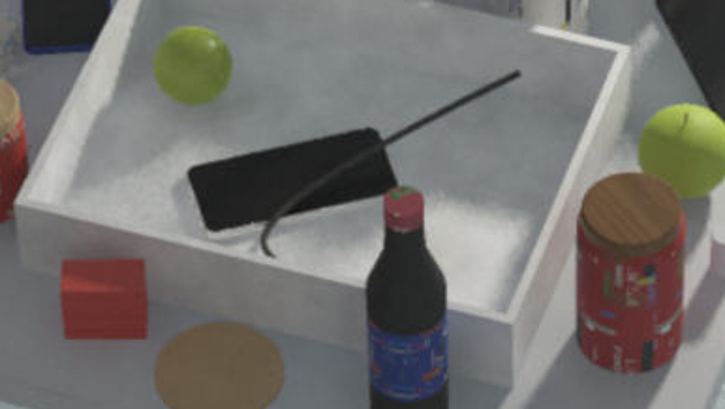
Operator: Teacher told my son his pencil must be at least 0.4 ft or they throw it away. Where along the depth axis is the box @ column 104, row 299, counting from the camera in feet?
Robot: 13.7 ft
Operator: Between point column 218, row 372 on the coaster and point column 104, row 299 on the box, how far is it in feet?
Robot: 0.3 ft
